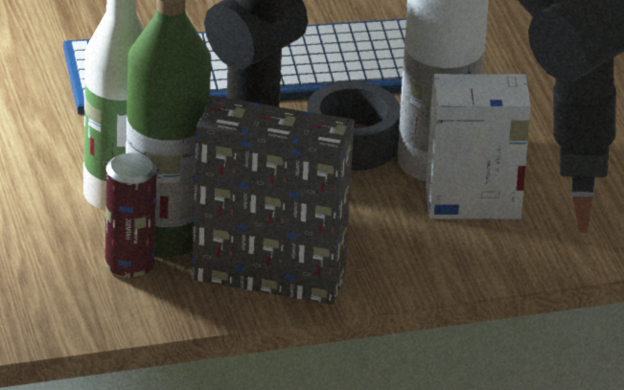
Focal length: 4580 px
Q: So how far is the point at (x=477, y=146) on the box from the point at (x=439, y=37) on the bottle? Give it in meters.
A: My estimate is 0.12 m.
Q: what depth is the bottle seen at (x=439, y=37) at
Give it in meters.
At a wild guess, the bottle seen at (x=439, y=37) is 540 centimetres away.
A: 4.95 m from the camera.
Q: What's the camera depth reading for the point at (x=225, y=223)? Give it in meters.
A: Roughly 4.85 m from the viewpoint.
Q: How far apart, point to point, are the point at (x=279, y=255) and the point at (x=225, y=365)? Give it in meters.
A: Around 1.39 m, point to point.
